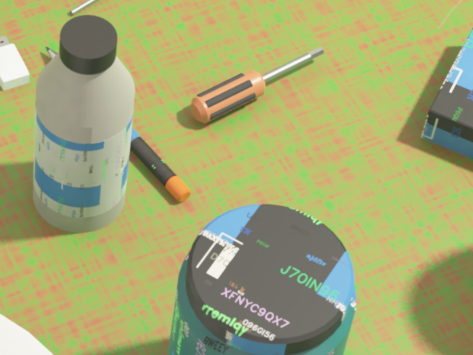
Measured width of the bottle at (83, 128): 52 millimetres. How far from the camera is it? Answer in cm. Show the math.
Actual size ≈ 5.2 cm (from the question)
Endpoints: (35, 121), (131, 126)
Apparent size = √((131 - 35)² + (126 - 121)²) = 96 px
Focal length ≈ 1930 px
Distance from the camera = focal length × actual size / apparent size = 1930 × 5.2 / 96 = 104.5 cm
